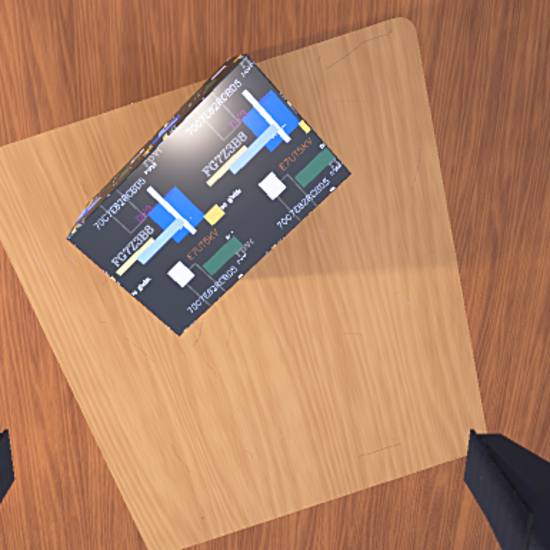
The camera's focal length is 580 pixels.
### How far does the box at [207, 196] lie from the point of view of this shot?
266 mm.

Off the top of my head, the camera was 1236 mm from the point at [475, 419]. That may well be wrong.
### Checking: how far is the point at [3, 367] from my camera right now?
358 mm.

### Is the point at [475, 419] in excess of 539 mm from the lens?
No.

